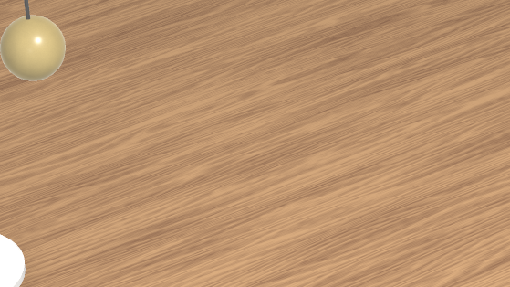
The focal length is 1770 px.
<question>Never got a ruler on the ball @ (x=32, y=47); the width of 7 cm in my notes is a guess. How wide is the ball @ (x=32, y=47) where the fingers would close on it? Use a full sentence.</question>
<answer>The width of the ball @ (x=32, y=47) is 6 cm.</answer>
